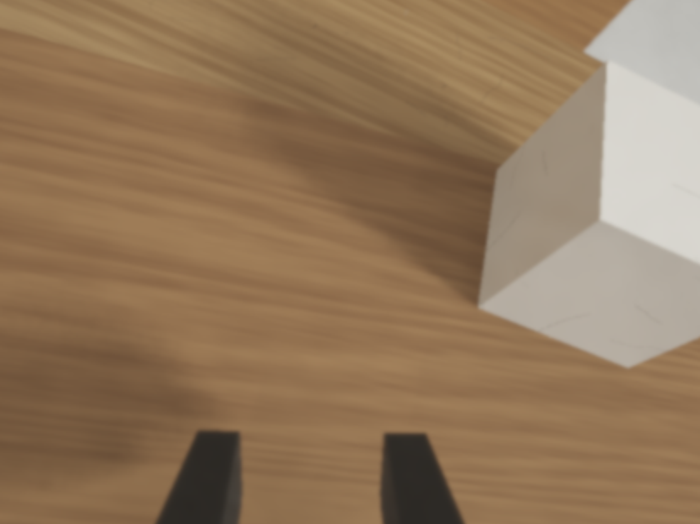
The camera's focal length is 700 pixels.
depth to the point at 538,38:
7.7 inches.
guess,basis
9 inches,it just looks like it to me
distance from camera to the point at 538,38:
7.7 inches.
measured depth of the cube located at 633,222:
4.6 inches.
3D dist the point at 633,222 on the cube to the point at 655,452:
2.2 inches.
